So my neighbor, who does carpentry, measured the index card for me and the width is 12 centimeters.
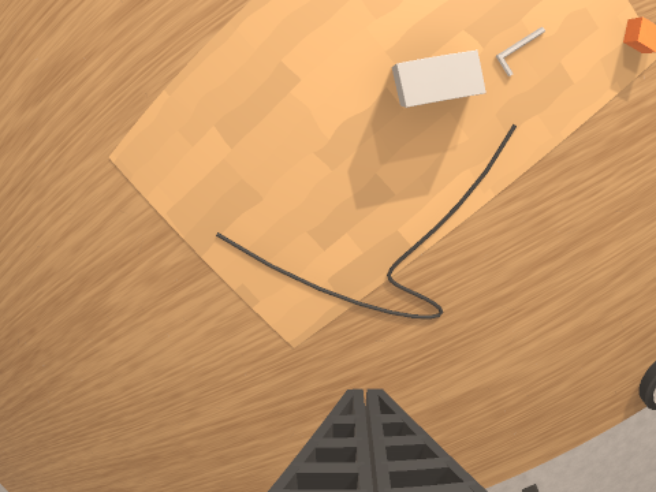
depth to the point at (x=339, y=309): 43 centimeters
